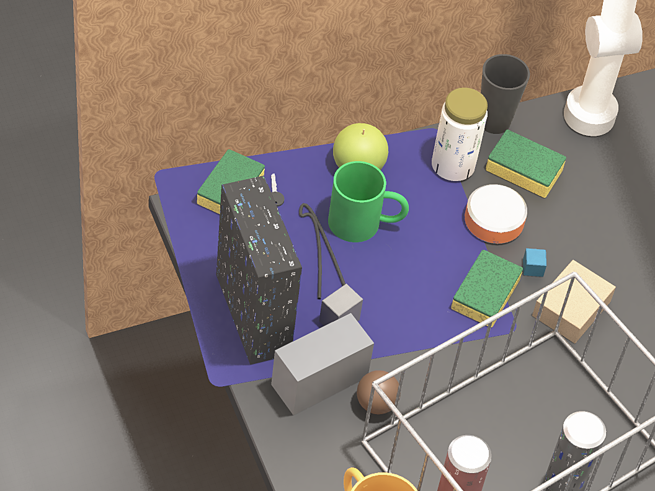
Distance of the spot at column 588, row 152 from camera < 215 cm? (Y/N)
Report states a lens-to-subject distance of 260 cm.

N

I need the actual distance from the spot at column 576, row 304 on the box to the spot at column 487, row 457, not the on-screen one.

34 cm

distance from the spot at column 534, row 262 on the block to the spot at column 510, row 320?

9 cm

